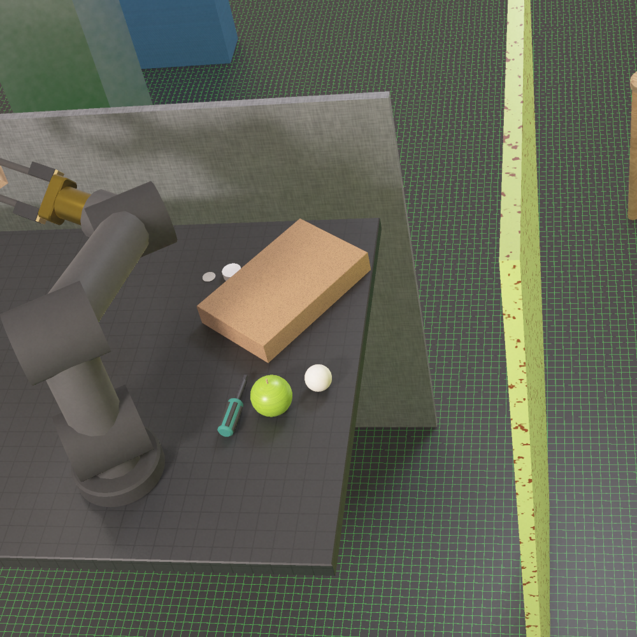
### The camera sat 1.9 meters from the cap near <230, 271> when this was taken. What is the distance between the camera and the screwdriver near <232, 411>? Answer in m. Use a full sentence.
The screwdriver near <232, 411> is at a depth of 1.68 meters.

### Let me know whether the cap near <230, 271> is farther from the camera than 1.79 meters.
Yes

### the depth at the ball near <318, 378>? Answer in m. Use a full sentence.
In camera coordinates, the ball near <318, 378> has a depth of 1.68 meters.

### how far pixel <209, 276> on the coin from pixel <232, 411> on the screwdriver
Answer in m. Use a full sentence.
Measured in 3D, the distance from pixel <209, 276> on the coin to pixel <232, 411> on the screwdriver is 0.31 meters.

